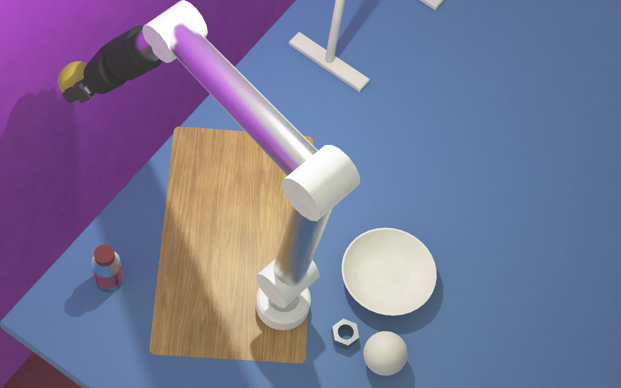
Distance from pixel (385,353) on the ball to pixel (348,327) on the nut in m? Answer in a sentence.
The Euclidean distance from pixel (348,327) on the nut to pixel (385,353) on the ball measures 0.09 metres.

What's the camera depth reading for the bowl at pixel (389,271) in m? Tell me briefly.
The bowl at pixel (389,271) sits 1.65 metres from the camera.

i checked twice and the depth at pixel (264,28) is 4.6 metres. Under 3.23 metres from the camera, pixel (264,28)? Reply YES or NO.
NO

